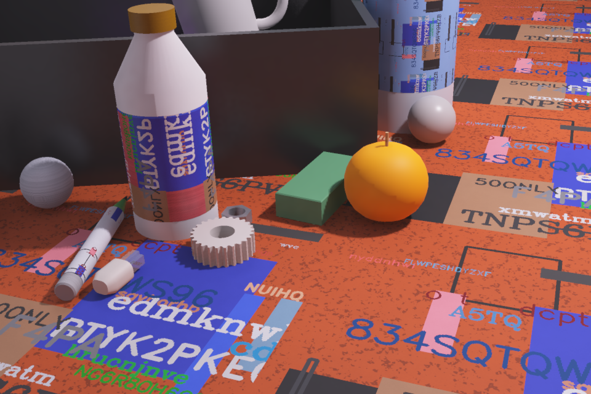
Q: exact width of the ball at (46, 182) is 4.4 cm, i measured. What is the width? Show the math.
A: Real size ≈ 4.4 cm (given)
So the width is 4.4 cm.
